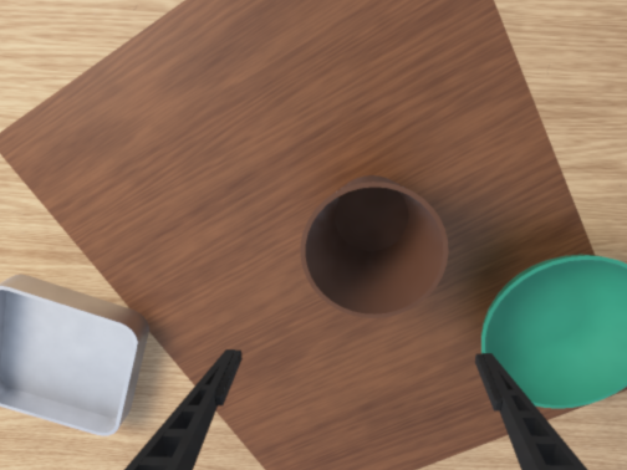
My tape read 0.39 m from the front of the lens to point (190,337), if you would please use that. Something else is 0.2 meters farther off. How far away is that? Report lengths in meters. That comes to 0.59 meters.
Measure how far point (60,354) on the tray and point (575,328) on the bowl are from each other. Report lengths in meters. Straight line: 0.451 meters.
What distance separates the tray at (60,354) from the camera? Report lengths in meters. The camera is 0.407 meters from the tray at (60,354).
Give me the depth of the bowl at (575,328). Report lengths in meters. Depth: 0.344 meters.
